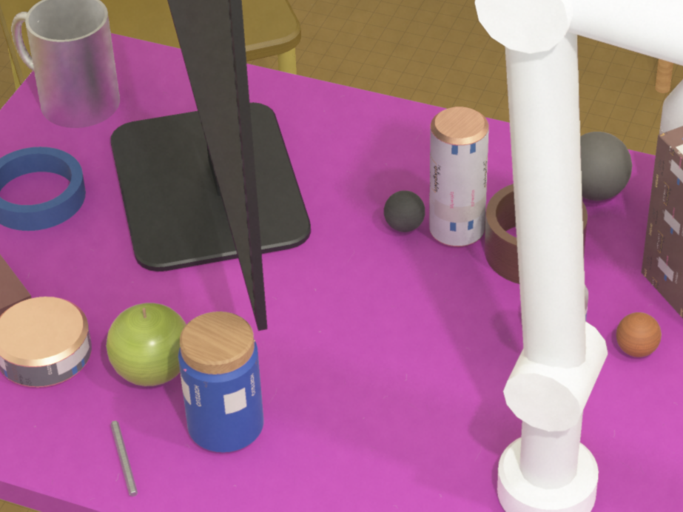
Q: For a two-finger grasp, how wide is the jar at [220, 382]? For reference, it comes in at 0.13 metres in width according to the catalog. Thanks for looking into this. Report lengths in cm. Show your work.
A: Physical span = 13.0 cm (as stated)
Answer: 13.0 cm
